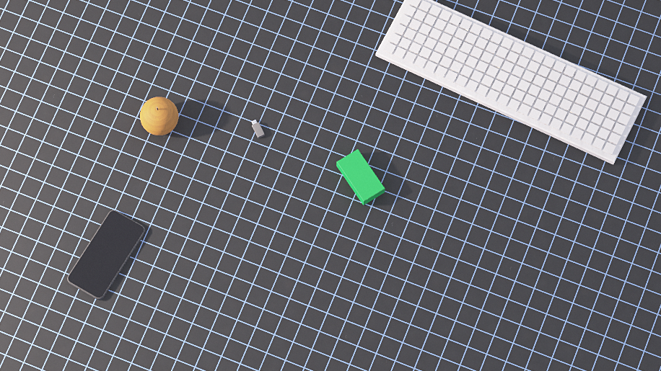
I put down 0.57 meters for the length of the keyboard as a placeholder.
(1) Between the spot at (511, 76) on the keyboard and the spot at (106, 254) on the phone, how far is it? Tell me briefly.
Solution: approx 0.73 meters
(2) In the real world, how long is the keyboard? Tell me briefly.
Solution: close to 0.43 meters
